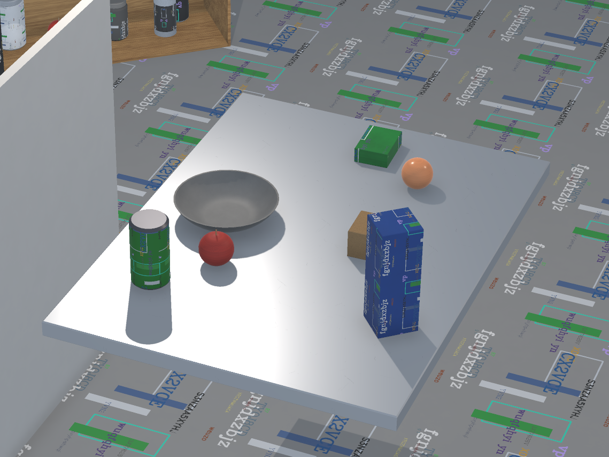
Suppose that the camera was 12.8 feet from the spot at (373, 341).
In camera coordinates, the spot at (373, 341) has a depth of 12.8 feet.
